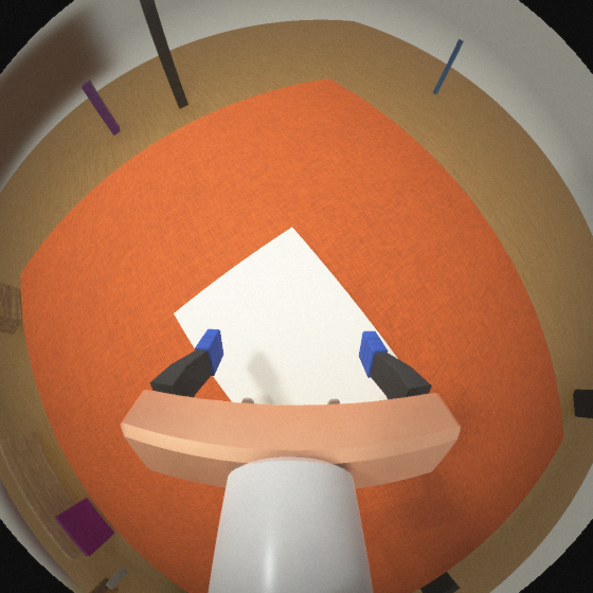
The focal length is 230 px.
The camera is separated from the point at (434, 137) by 119 cm.
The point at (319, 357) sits 18 cm from the camera.
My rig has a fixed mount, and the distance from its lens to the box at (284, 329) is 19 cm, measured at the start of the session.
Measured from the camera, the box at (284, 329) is 19 cm away.
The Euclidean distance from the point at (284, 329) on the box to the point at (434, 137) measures 190 cm.
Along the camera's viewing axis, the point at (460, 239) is 26 cm out.
